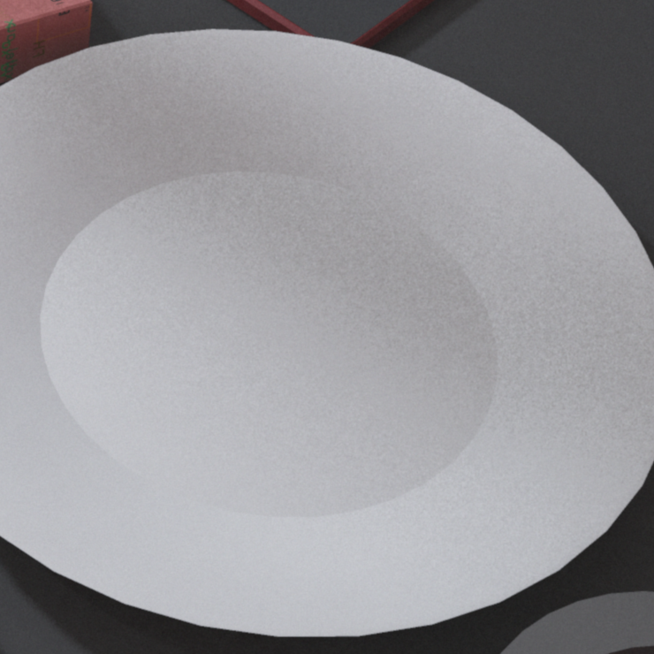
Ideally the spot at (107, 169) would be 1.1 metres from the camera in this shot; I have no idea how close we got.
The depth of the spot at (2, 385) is 0.731 metres.
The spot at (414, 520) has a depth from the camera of 0.721 metres.
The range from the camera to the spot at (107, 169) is 0.801 metres.
